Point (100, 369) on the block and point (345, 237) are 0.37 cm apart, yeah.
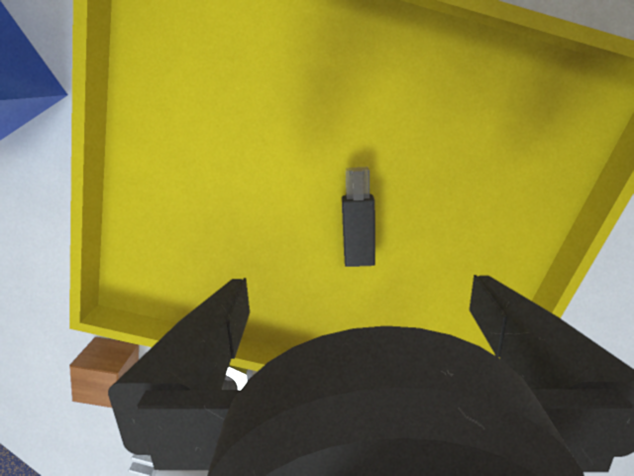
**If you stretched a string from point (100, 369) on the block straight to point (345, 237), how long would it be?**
It looks closer to 16.2 cm, so I'd double-check that 0.37 cm.

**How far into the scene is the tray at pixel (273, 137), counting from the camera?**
20 cm.

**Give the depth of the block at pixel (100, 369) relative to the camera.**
23 cm.

